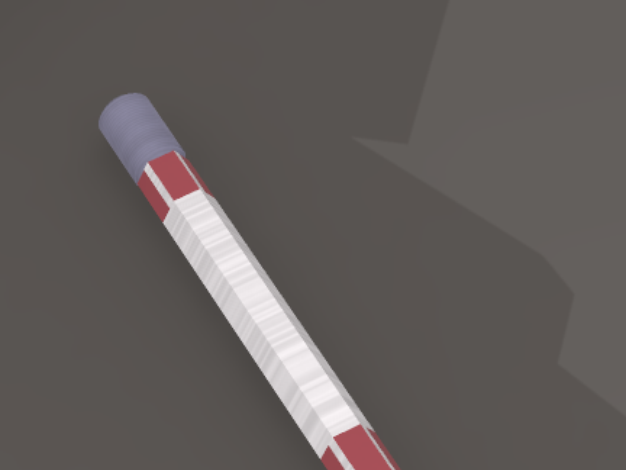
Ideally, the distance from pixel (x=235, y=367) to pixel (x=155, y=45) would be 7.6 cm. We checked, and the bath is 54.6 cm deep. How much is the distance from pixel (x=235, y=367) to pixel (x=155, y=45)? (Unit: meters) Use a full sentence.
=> A string stretched from pixel (x=235, y=367) to pixel (x=155, y=45) would measure 0.061 metres.
